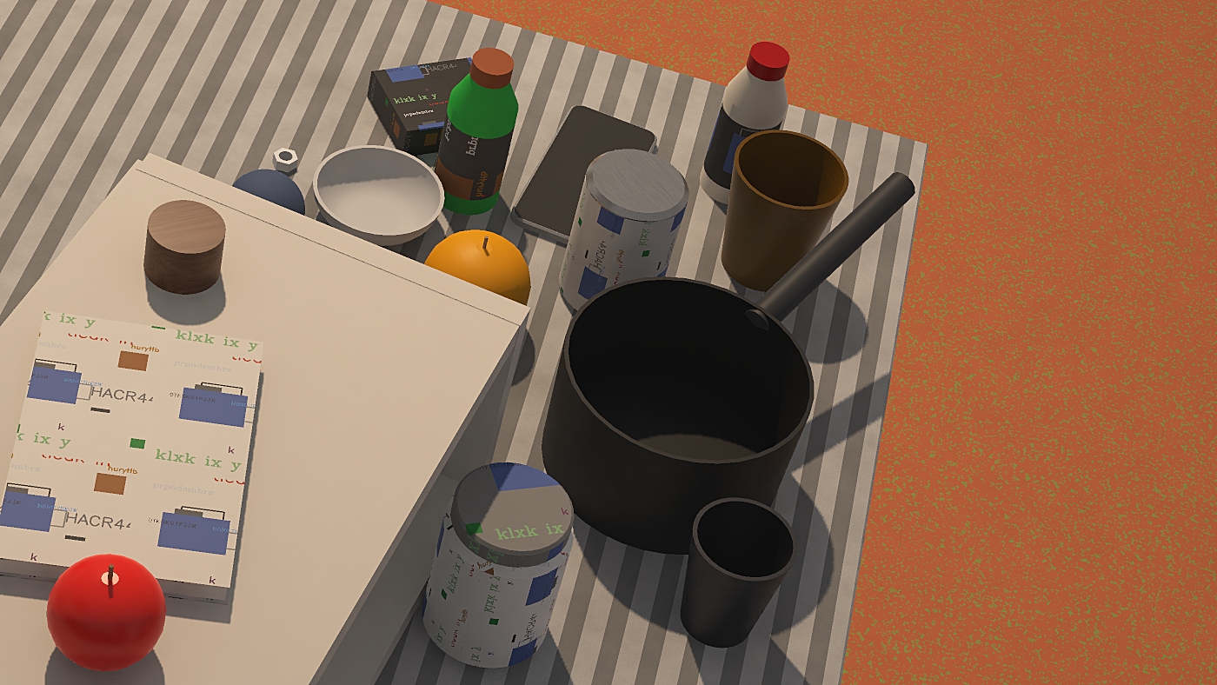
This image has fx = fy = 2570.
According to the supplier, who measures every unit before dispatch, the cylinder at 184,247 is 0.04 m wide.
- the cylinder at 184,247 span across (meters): 0.04
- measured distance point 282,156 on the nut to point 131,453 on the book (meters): 0.46
